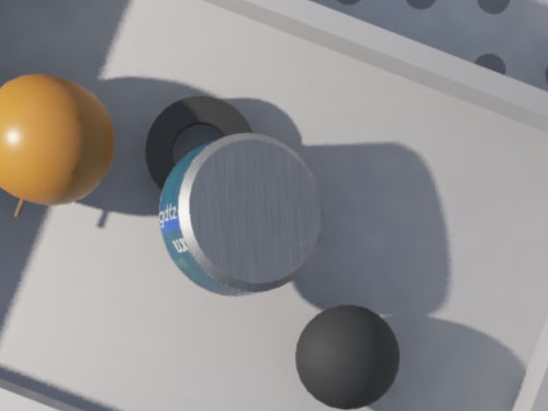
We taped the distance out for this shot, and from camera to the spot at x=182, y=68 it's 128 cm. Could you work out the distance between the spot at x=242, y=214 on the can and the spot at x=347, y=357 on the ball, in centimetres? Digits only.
9
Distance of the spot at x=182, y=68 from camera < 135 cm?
yes
